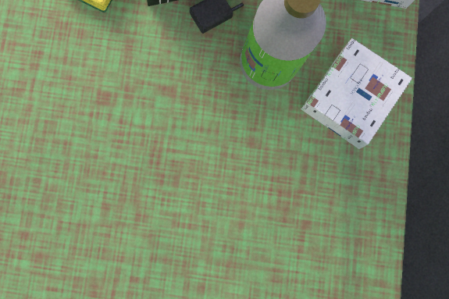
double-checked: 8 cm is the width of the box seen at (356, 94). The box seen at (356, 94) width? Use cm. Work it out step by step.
True size = 8.0 cm (given)
There's nothing to calculate: the width is 8.0 cm.
